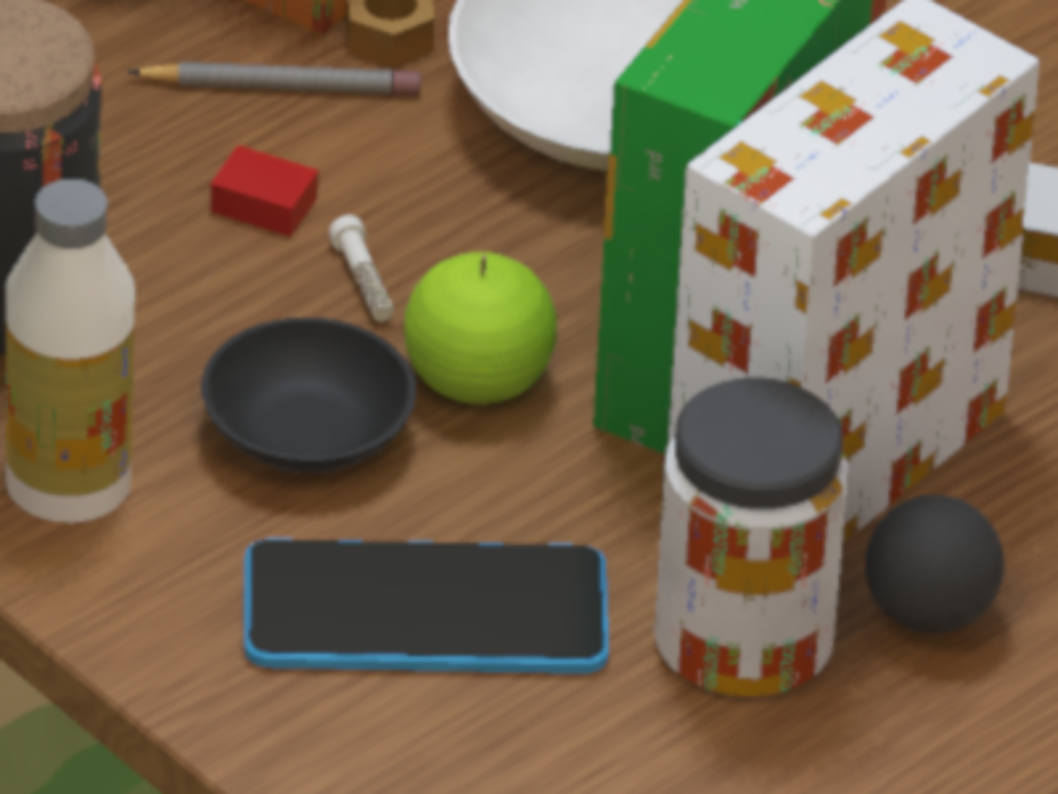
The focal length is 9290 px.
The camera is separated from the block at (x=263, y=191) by 4.14 metres.
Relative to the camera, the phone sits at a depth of 3.95 metres.
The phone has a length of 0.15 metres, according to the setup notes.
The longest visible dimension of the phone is 0.15 metres.
